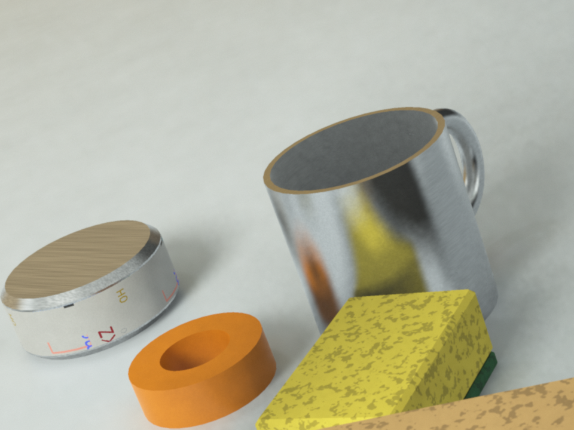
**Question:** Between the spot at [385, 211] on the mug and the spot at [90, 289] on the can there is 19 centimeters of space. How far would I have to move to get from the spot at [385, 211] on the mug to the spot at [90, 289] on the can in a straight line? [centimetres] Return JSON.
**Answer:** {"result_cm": 19}

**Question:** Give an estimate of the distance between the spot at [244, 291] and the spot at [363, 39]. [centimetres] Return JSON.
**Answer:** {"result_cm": 38.4}

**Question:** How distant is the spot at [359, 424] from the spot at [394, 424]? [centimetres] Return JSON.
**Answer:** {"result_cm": 1.1}

